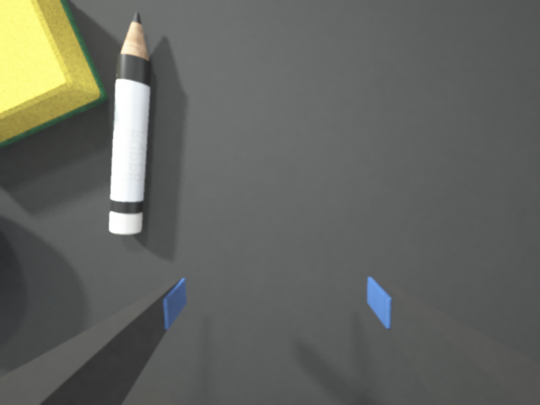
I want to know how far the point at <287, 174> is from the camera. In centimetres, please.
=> 17 cm.
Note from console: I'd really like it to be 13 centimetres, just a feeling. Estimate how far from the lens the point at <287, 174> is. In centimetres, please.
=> 17 cm.
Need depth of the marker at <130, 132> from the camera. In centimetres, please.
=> 15.5 cm.
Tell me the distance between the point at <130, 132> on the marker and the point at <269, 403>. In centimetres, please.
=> 20.2 cm.
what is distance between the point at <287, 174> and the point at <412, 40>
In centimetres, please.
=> 10.6 cm.
